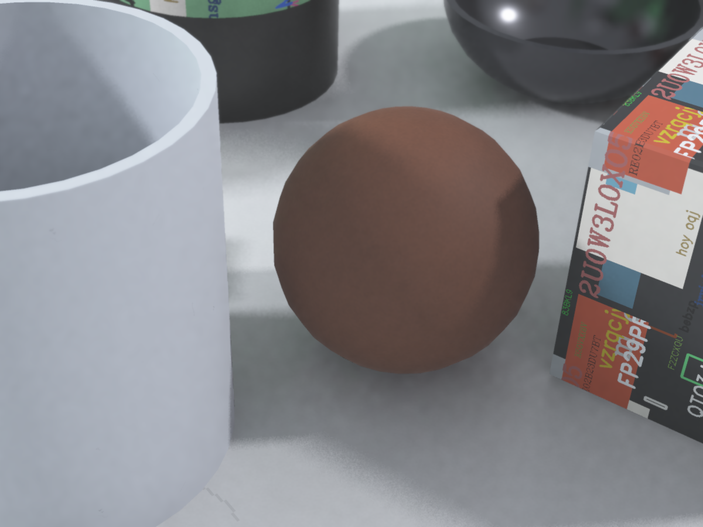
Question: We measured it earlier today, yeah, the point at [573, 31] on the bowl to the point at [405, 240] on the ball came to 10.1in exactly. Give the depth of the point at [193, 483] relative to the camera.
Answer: Roughly 10.8in.

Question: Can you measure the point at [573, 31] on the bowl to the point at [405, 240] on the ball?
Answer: 10.1in.

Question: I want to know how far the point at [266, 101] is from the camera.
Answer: Roughly 16.8in.

